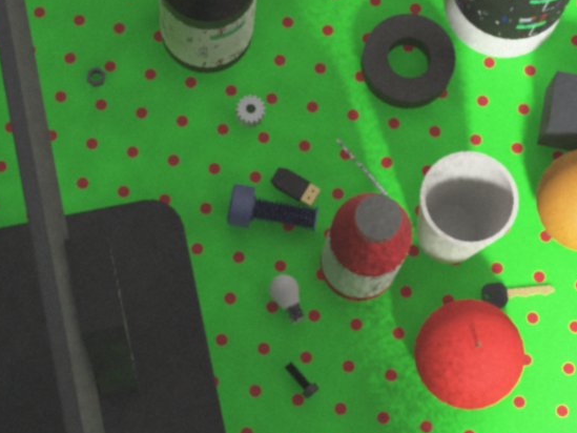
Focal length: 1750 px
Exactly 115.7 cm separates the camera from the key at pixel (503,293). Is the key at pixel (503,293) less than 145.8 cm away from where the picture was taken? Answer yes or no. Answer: Yes
